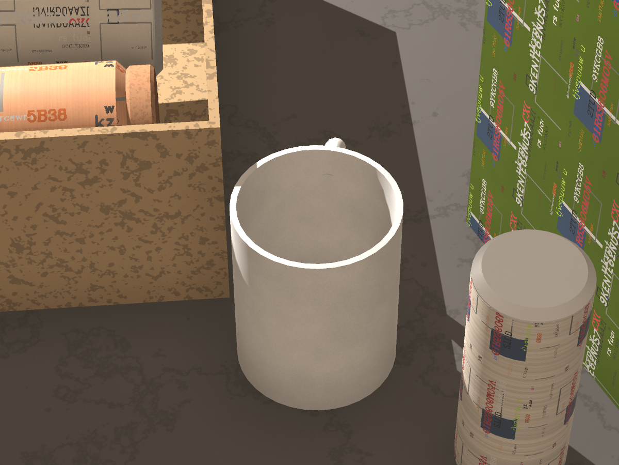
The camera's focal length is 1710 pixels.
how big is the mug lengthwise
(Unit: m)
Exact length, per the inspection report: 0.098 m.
0.098 m

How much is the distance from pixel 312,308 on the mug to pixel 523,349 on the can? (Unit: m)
0.084 m

